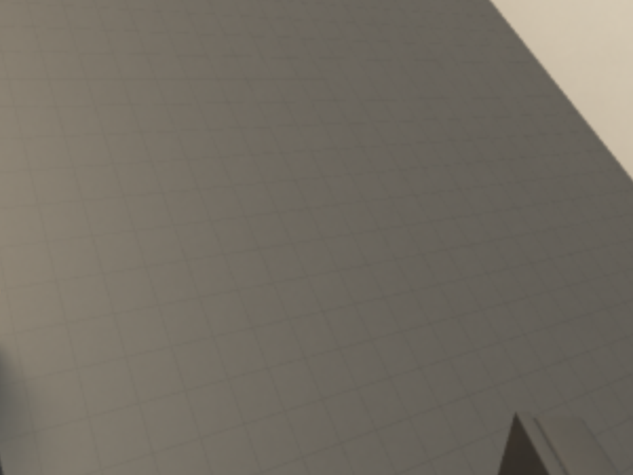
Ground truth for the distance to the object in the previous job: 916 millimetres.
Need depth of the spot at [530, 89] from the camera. around 482 millimetres
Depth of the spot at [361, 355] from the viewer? around 273 millimetres
